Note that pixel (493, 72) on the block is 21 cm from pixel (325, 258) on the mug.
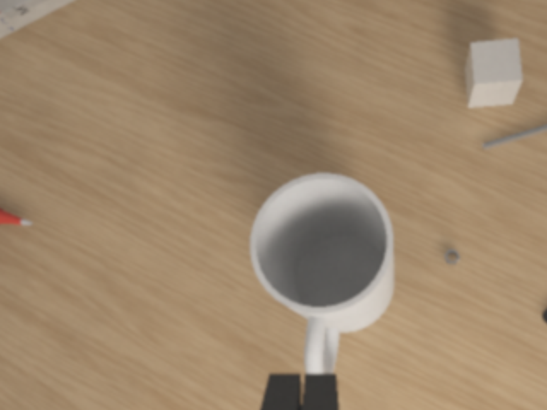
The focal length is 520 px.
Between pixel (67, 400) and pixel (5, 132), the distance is 28.1 cm.
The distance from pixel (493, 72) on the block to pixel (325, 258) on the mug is 21 cm.
